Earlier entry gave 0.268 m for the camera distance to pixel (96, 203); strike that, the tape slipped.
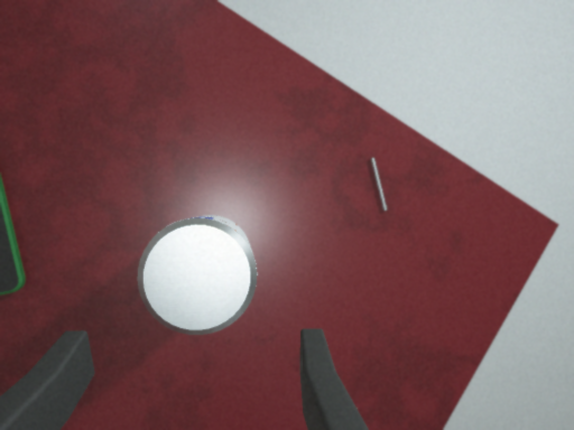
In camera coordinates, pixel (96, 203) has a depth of 0.349 m.
